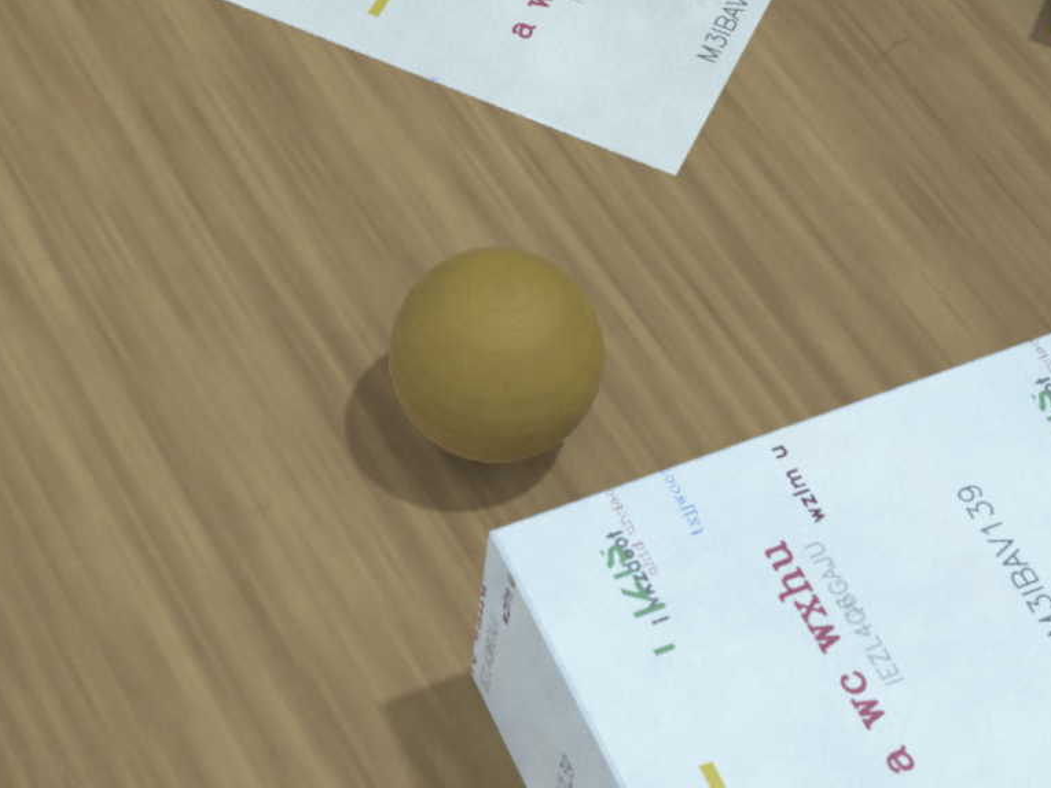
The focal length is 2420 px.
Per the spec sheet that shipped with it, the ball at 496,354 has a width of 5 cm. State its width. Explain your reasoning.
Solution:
Real span = 5.0 cm, as given
So the width is 5.0 cm.
